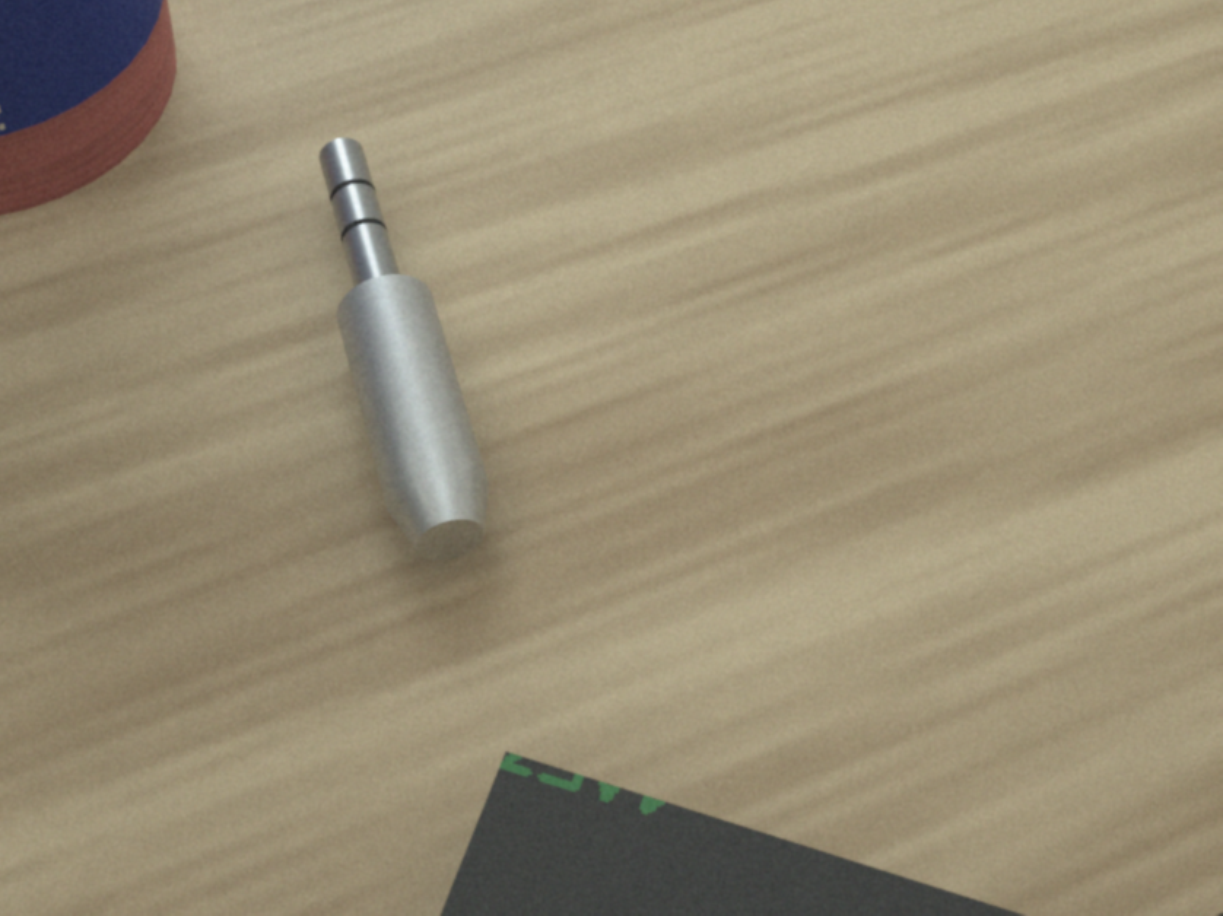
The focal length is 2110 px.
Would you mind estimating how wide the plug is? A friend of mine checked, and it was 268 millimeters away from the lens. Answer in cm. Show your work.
Distance from the camera ~ 26.8 cm (from the question)
Edges: (349, 361), (442, 335)
Size in the image = sqrt((442 - 349)**2 + (361 - 335)**2) = 97 px
Actual size = distance from the camera * size in the image / focal length = 26.8 * 97 / 2110 = 1.2 cm
